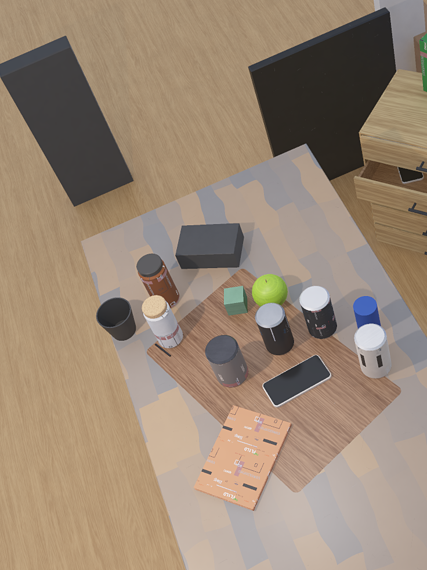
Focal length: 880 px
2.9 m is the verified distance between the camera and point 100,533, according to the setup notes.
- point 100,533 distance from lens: 2.9 m.
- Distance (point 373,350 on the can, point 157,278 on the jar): 0.55 m.
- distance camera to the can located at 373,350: 1.82 m.
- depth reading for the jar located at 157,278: 2.07 m.
